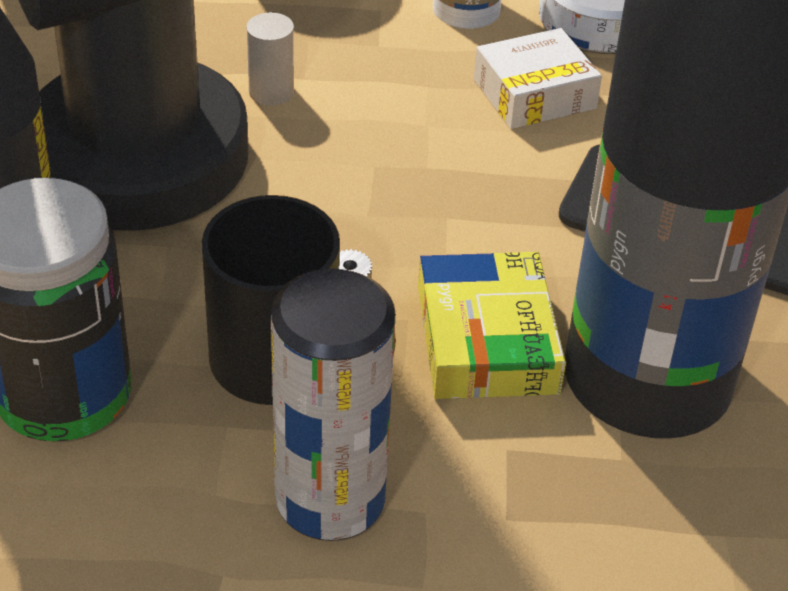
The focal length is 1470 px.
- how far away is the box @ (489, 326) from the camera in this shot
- Approximately 0.763m.
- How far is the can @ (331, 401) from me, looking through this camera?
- Its depth is about 0.624m.
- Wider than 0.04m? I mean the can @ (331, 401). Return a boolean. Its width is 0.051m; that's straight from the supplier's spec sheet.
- true
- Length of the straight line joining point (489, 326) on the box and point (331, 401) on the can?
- It comes to 0.163m.
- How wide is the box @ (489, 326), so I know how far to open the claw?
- 0.068m
